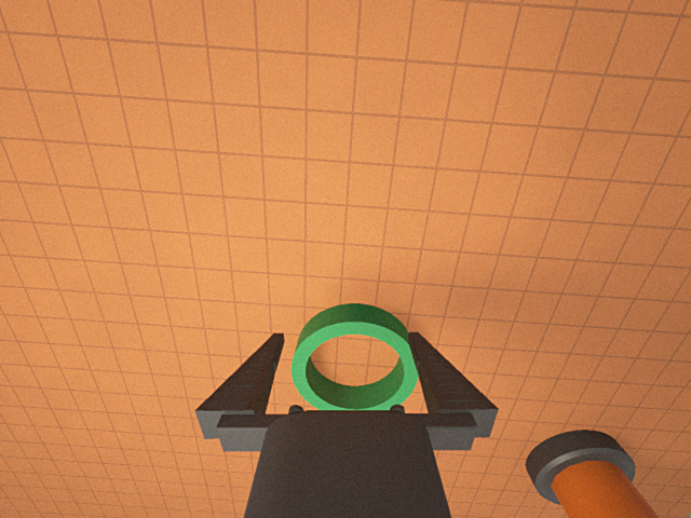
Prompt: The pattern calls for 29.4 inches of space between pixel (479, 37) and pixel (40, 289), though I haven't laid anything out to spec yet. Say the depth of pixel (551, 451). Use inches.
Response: It's about 10.5 inches away.

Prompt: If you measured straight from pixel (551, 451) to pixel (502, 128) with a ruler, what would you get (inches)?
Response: My estimate is 11.6 inches.

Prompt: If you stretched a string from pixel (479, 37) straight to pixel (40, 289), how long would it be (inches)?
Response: Looks like 13.8 inches.

